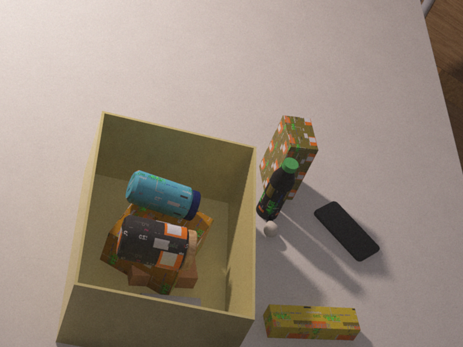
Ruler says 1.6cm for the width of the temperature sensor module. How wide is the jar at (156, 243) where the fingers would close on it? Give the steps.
Distance ≈ 173.5 cm
Edge pixels: (152, 265), (161, 221)
Size in pixels = √((161 - 152)² + (265 - 221)²) = 45 px
Focal length ≈ 1010 px
True size = distance × size in pixels / focal length = 173.5 × 45 / 1010 = 7.7 cm
